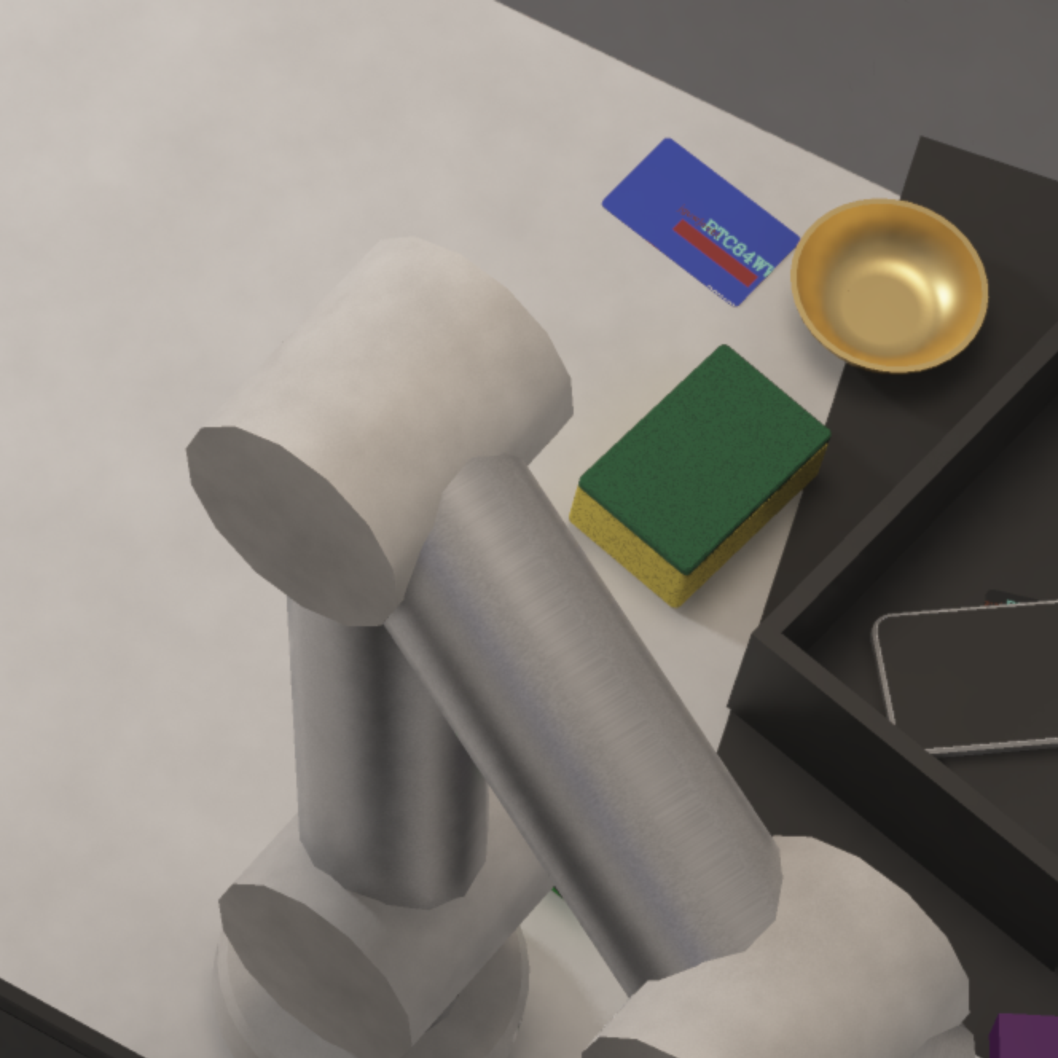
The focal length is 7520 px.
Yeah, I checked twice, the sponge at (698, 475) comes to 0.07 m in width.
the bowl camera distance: 3.36 m
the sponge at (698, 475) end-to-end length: 0.11 m
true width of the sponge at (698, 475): 0.07 m
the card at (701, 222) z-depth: 3.36 m
